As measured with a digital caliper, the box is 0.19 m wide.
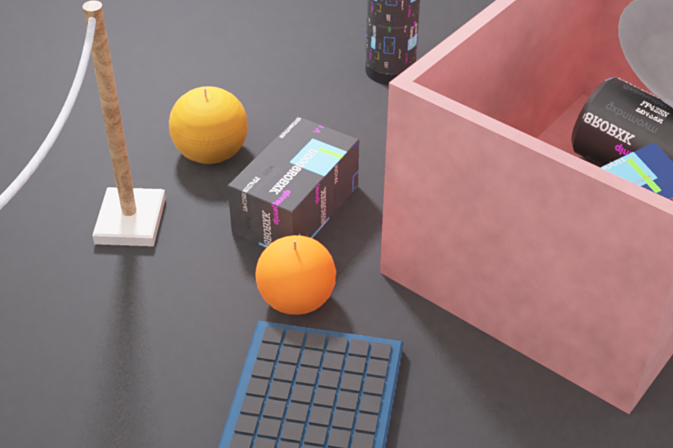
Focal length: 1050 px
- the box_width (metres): 0.19
